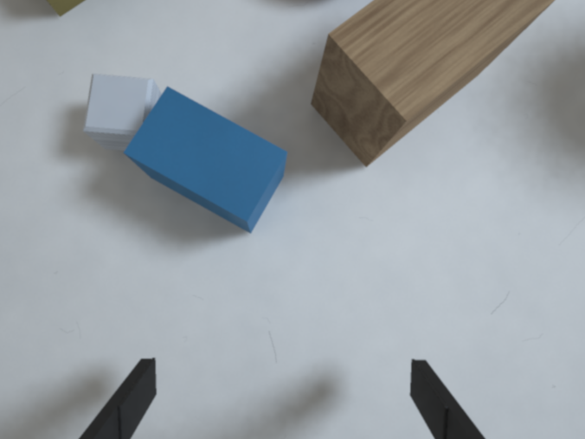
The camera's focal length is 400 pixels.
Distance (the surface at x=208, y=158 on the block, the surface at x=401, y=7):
8.5 cm
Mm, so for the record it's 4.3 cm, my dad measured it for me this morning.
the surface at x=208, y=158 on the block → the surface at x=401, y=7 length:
4.3 cm
